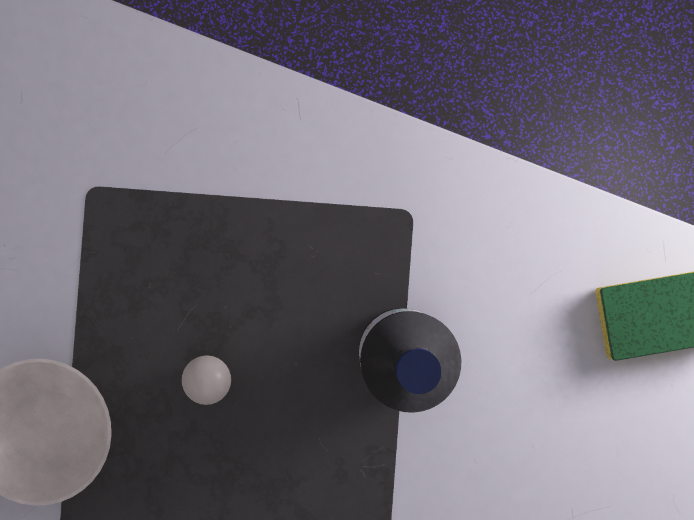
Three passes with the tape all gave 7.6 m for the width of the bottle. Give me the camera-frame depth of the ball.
118.8cm
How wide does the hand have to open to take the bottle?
Roughly 7.6cm. The 7.6 m figure must have the wrong number or unit.
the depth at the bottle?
93.1cm
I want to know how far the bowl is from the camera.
122.6cm
